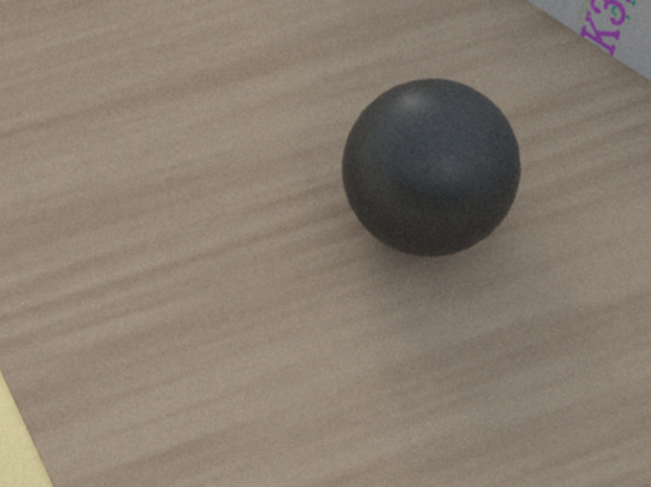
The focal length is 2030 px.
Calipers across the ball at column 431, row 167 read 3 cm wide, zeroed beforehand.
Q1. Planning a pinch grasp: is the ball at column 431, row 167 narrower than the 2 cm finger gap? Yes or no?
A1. No

